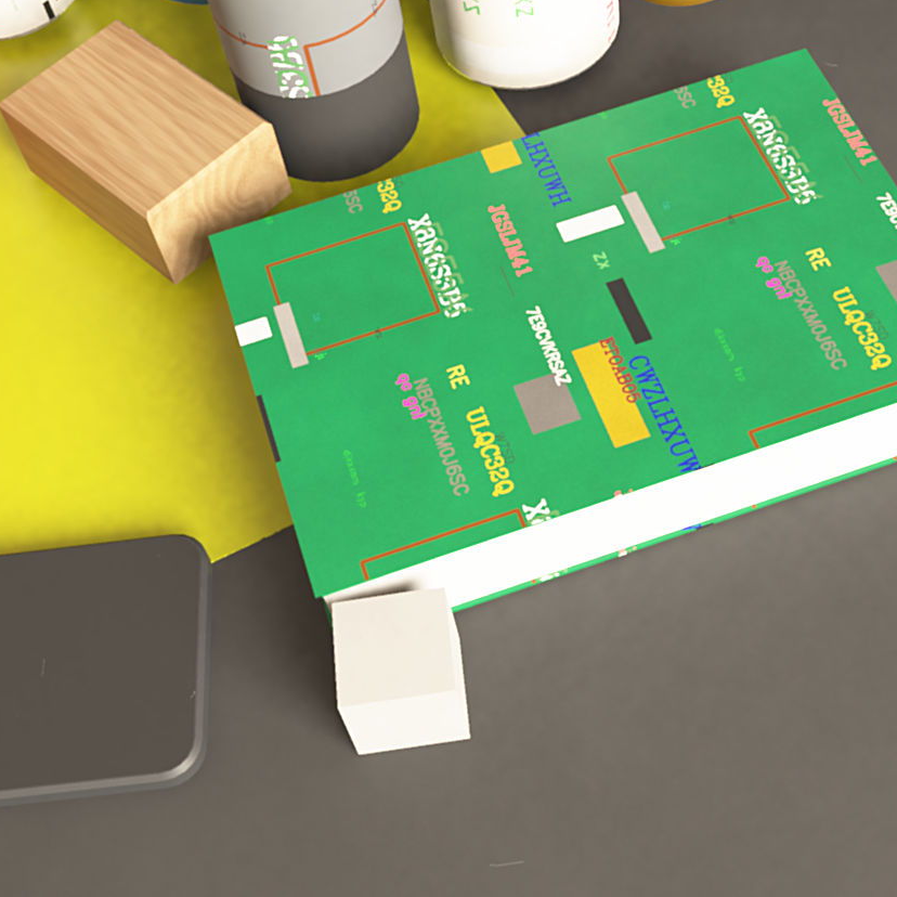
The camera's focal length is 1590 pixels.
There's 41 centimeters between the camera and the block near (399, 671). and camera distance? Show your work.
Distance from the camera: about 41.0 cm, as given
So the depth is 41.0 cm.
